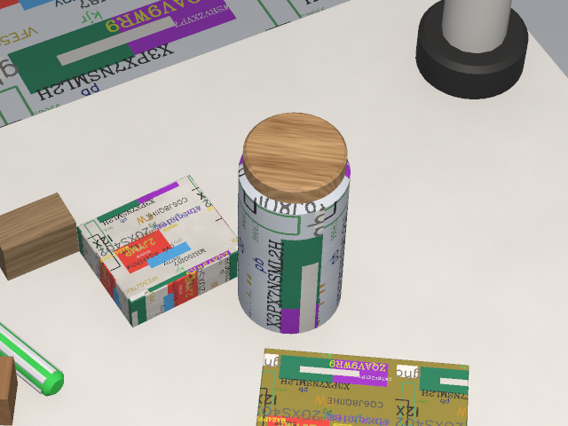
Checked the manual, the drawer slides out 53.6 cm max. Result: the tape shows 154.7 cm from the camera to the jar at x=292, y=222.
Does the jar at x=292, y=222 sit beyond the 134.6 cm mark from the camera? yes
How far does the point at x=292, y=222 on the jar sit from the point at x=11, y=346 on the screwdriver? 28.5 cm
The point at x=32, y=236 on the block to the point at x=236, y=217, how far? 19.9 cm
